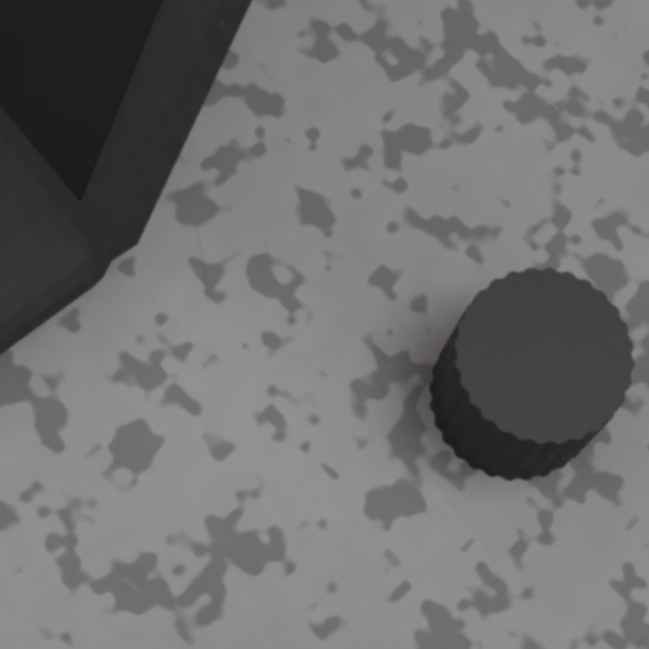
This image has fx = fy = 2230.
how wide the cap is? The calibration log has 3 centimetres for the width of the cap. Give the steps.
Real size ≈ 3.0 cm (your figure)
There's nothing to calculate: the width is 3.0 cm.
